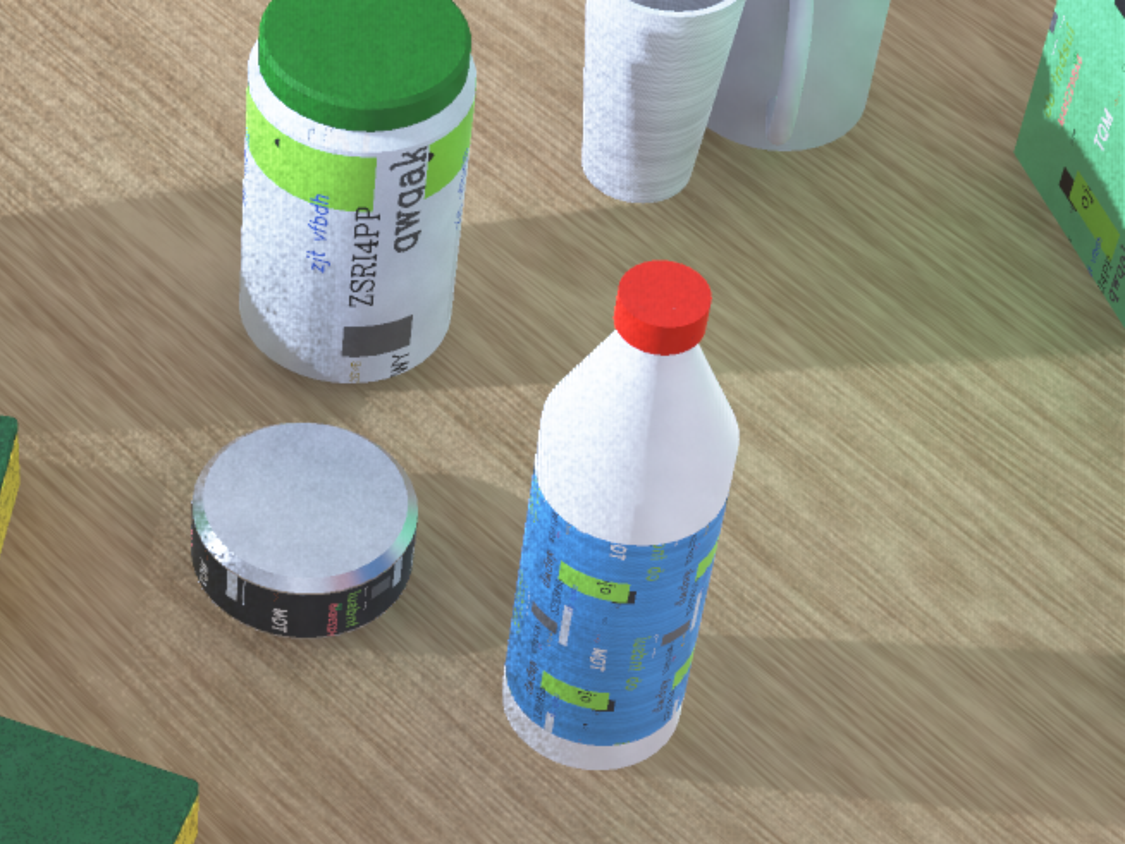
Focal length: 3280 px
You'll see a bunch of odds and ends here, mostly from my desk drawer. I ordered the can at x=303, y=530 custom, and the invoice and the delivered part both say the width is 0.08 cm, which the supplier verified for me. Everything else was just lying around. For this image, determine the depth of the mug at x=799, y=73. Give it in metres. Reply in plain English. 1.33 m, roughly.
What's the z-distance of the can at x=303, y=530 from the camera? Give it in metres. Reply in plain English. It's 1.22 m away.
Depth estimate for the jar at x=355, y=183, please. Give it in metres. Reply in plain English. 1.22 m from the camera.
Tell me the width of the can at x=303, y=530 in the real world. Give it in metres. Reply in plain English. I think there's been a mix-up: it looks like 0.08 m, not 0.08 cm.
